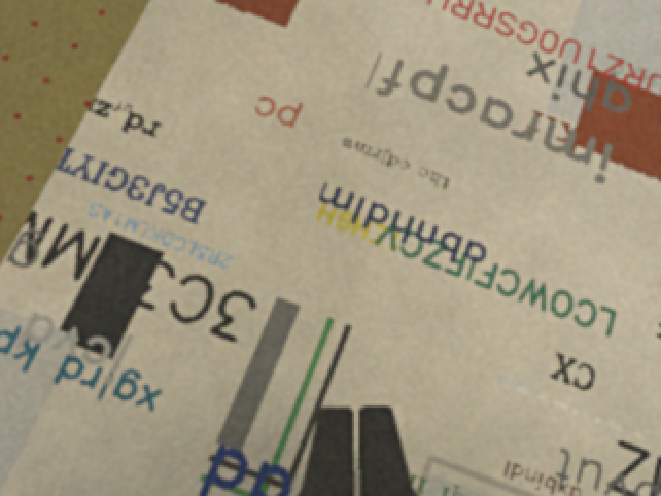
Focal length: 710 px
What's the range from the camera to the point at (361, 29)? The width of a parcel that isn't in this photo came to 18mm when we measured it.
169mm
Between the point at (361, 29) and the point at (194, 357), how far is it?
85mm
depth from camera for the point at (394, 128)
161mm
